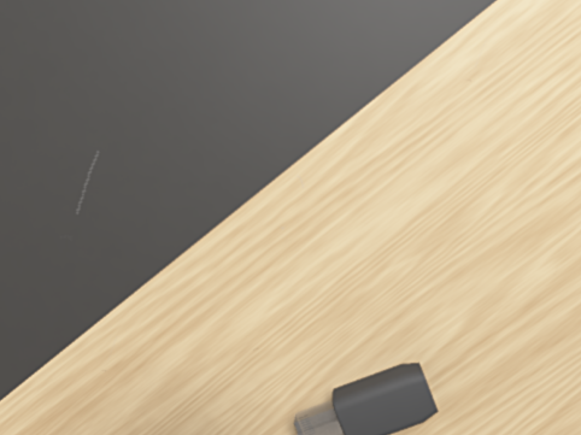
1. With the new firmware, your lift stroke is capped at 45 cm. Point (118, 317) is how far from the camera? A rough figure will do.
18 cm
